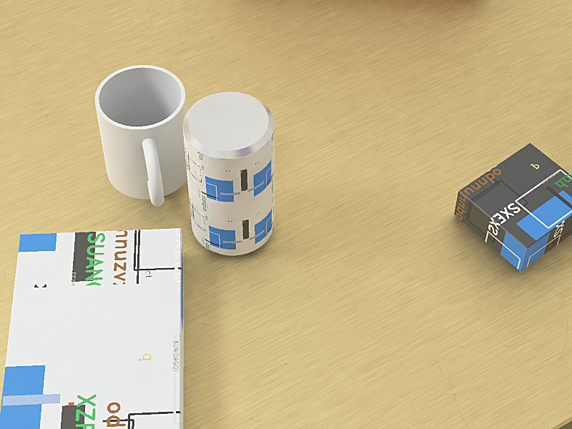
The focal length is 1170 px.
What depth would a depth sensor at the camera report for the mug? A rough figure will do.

90 centimetres

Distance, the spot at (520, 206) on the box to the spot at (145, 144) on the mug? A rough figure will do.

29 centimetres

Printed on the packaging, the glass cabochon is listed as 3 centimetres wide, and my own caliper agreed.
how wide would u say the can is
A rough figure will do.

6 centimetres

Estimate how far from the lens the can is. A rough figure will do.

84 centimetres

